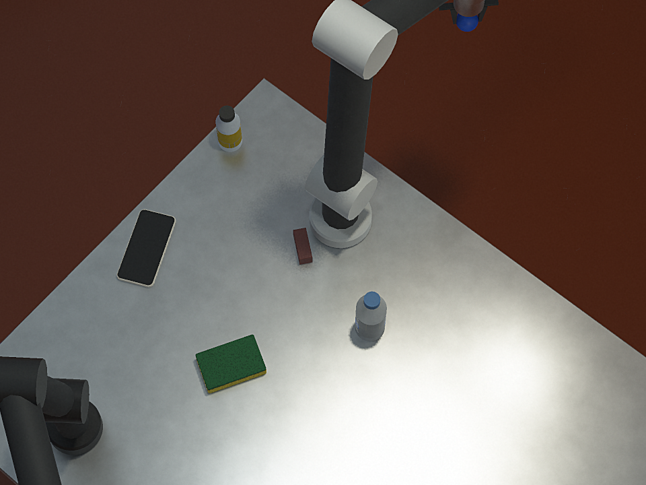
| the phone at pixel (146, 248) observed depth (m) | 2.8 |
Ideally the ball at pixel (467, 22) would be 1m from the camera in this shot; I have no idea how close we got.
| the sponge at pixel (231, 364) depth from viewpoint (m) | 2.7 |
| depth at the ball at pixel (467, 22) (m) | 2.7 |
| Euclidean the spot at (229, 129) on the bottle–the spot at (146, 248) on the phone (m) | 0.3 |
